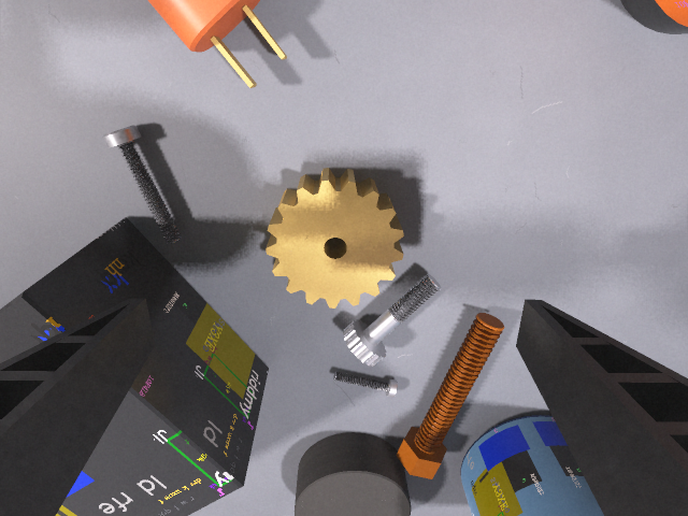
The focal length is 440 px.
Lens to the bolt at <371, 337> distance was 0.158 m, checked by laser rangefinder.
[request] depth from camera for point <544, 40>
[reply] Seen from the camera, point <544, 40> lies at a depth of 0.131 m.
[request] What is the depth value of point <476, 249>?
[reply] Along the camera's viewing axis, point <476, 249> is 0.158 m out.
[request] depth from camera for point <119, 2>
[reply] The camera sees point <119, 2> at a depth of 0.124 m.
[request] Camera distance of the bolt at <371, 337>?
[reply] The z-distance from the camera to the bolt at <371, 337> is 0.158 m.
